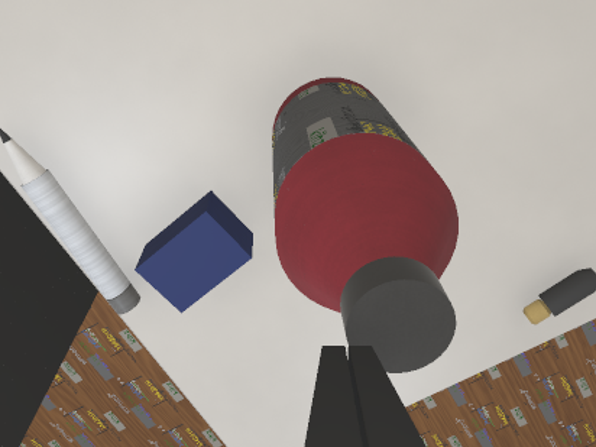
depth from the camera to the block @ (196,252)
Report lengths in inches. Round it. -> 13 inches
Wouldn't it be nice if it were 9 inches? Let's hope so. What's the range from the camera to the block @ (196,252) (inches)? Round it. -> 13 inches
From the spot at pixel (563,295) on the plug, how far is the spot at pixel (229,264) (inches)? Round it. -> 8 inches
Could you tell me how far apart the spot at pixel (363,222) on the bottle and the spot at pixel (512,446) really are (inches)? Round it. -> 54 inches
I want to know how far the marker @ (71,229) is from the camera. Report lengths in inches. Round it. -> 13 inches
